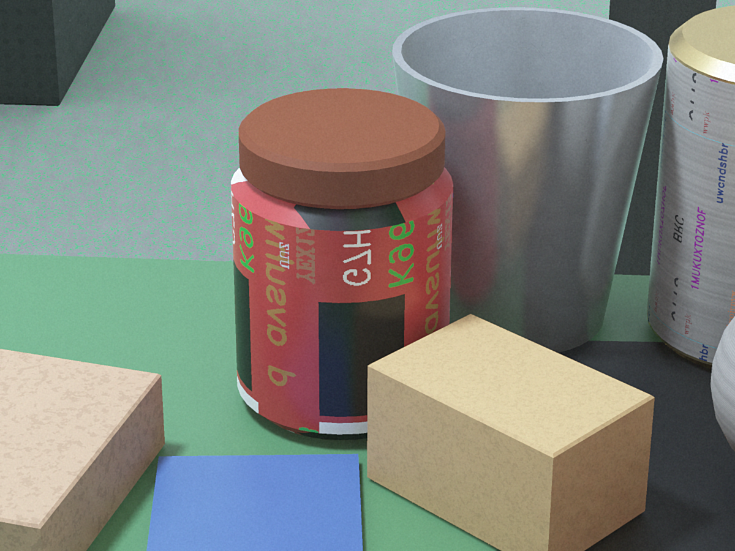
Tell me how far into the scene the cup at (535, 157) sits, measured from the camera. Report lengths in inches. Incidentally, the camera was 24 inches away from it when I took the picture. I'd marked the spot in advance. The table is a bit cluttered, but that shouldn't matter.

24 inches

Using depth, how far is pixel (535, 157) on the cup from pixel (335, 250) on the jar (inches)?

3.2 inches

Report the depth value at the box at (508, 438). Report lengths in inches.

21 inches

